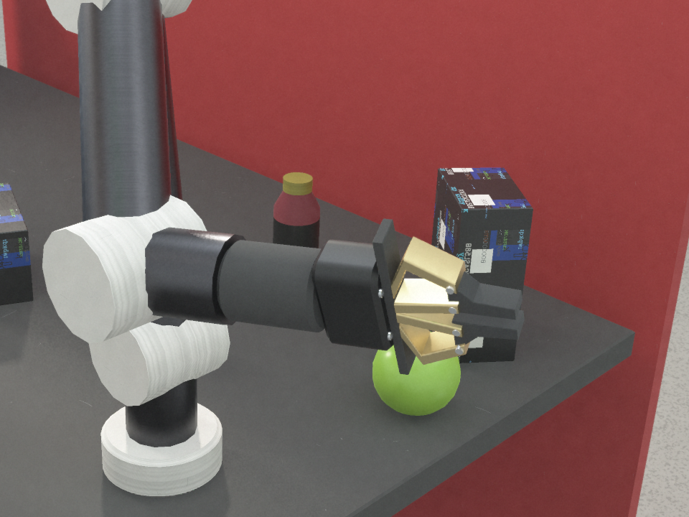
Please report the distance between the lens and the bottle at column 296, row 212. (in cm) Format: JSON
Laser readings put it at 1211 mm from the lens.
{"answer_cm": 121.1}
